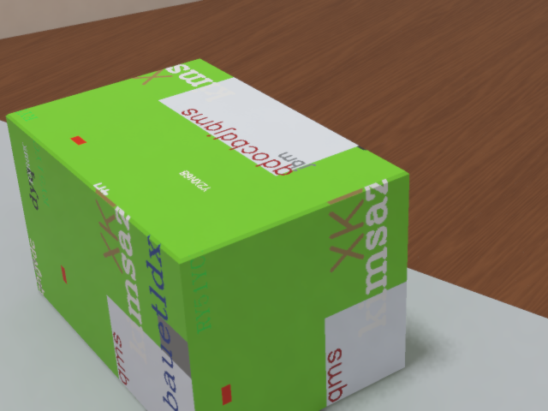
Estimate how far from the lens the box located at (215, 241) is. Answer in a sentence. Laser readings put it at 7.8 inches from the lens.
It's 7.8 inches, as stated.
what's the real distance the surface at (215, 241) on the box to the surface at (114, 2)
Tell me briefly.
Straight line: 97.5 inches.
